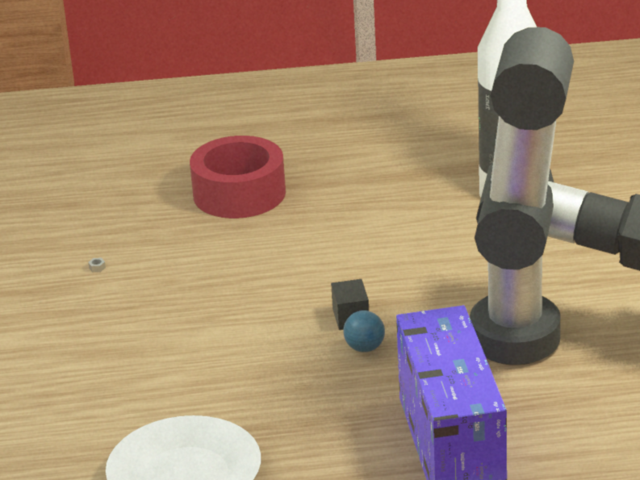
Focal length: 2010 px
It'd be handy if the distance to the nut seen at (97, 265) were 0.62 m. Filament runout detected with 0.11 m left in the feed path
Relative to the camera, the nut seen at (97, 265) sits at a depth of 2.22 m.
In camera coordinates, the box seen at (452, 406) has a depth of 1.81 m.
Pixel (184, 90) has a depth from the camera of 2.57 m.
